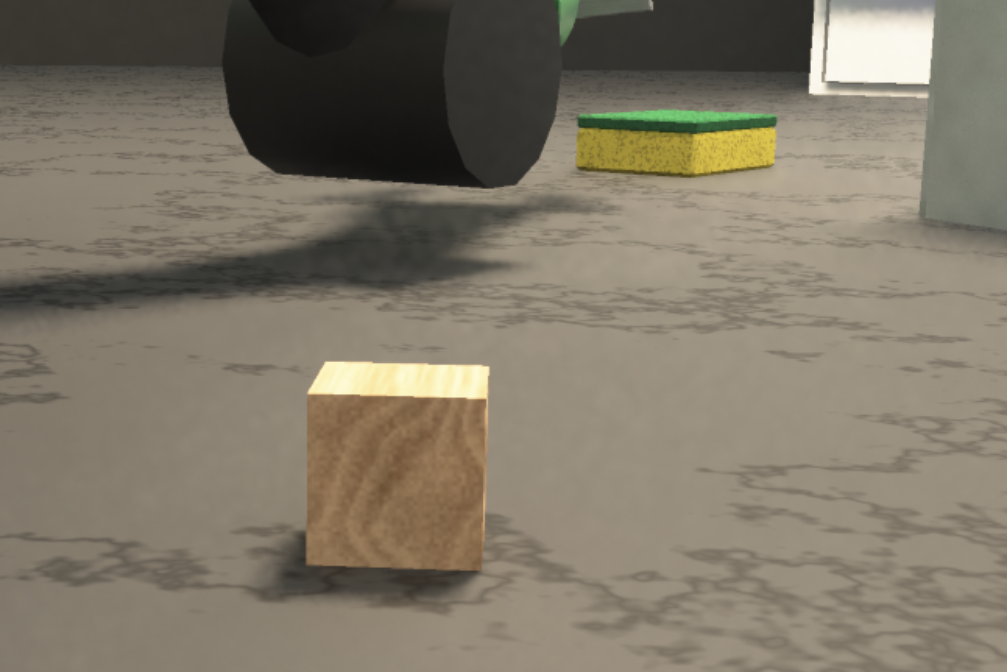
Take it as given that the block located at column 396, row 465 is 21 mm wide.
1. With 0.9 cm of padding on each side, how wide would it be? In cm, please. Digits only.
3.9
